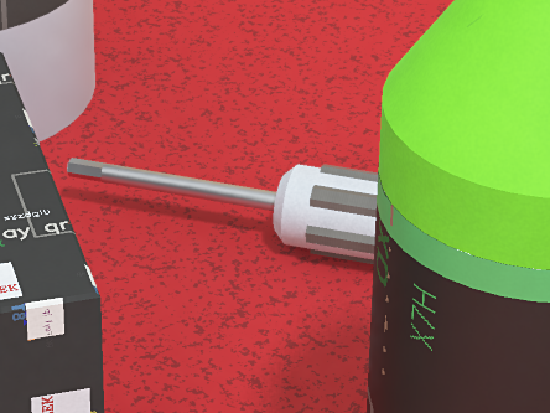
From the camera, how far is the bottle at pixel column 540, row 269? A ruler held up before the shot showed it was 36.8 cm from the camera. You said it's 36.8 cm.
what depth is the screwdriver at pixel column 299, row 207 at Depth: 50.8 cm.
